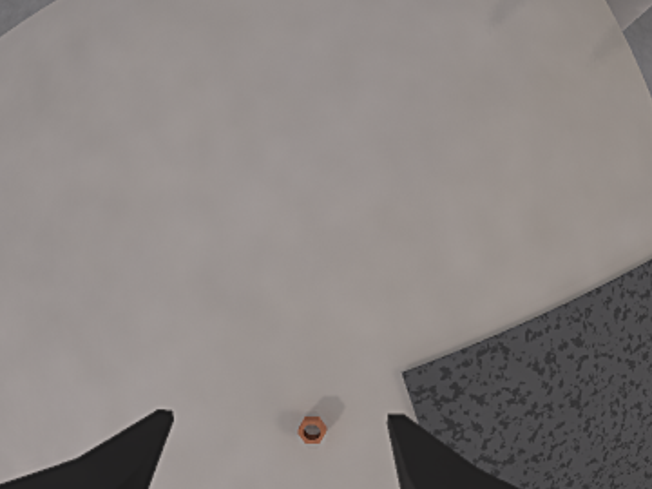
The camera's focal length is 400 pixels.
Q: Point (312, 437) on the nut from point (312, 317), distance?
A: 0.063 m
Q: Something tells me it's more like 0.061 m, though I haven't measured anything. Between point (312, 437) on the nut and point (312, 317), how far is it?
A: 0.063 m
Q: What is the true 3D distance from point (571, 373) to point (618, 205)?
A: 0.102 m
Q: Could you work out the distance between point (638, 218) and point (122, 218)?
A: 0.303 m
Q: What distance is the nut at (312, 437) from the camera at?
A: 0.191 m
